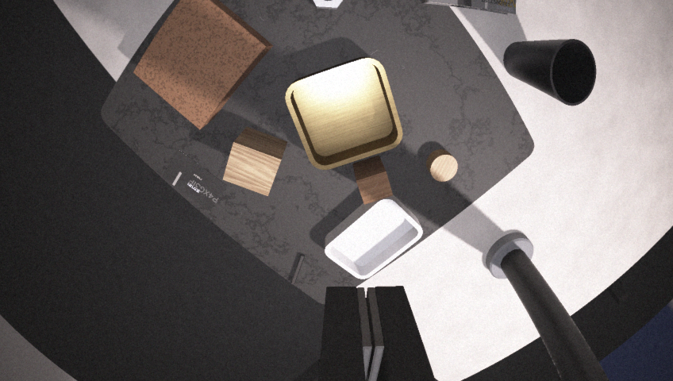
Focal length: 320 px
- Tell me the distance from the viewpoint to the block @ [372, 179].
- Approximately 14.3 inches.
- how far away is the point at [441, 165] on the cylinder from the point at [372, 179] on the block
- Approximately 4 inches.
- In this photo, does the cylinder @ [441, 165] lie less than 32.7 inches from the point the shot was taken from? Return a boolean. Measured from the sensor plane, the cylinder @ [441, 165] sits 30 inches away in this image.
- True.
